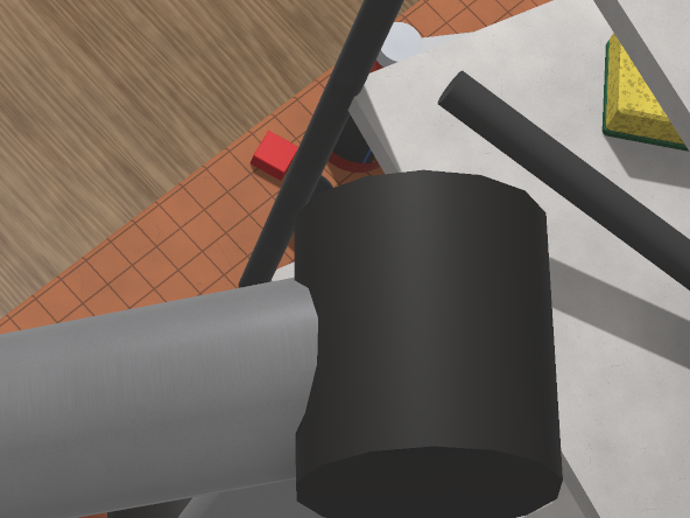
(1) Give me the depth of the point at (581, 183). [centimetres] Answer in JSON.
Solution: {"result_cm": 113.7}
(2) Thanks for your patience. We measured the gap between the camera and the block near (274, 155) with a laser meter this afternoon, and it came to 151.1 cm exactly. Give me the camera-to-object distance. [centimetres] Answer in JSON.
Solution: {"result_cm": 151.1}
